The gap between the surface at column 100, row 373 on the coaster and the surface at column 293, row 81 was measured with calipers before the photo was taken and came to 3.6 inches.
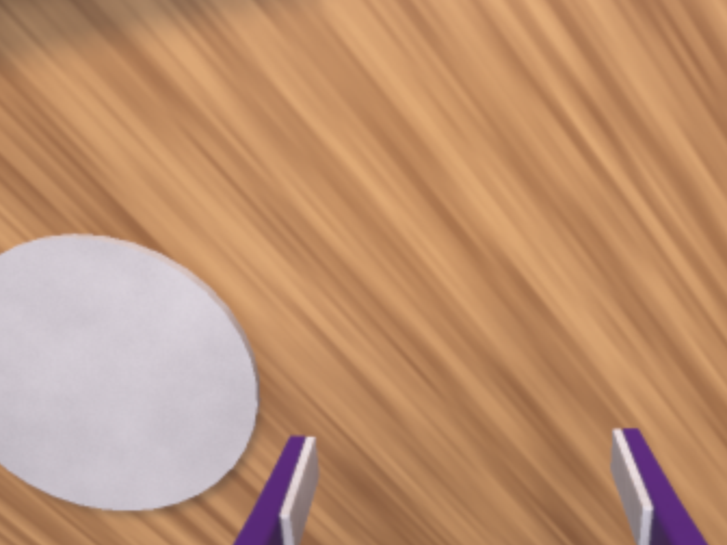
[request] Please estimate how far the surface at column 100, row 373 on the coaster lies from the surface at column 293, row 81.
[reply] 3.6 inches
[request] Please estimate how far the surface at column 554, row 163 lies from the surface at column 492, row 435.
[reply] ~3 inches
